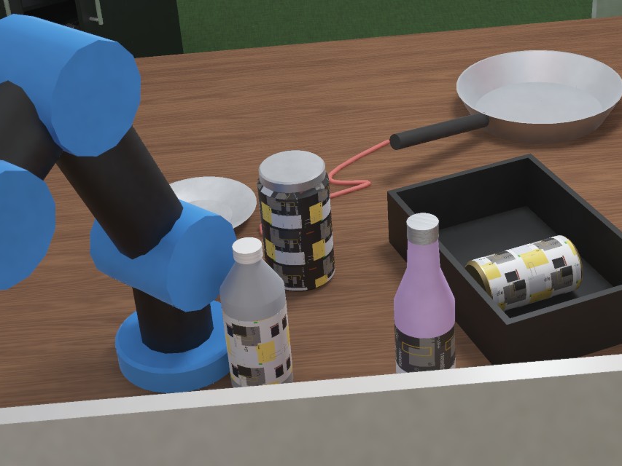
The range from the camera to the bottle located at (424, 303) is 116.4 cm.
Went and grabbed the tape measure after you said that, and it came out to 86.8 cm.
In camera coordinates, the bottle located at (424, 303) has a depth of 86.8 cm.
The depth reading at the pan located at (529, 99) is 136 cm.
